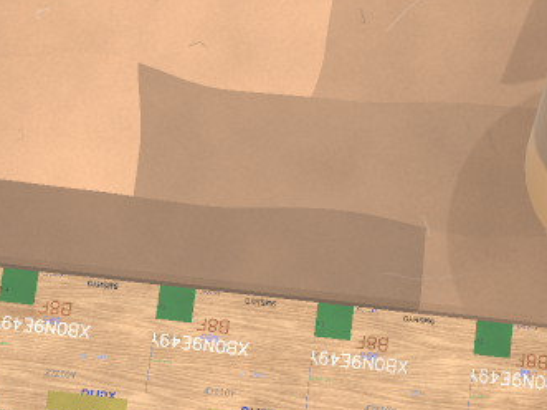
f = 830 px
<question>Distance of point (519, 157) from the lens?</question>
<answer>Roughly 226 millimeters</answer>
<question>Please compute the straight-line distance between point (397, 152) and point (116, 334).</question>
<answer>Roughly 977 millimeters</answer>
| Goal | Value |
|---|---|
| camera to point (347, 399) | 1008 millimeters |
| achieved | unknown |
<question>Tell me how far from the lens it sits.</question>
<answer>Roughly 1107 millimeters</answer>
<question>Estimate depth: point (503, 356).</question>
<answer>Roughly 1093 millimeters</answer>
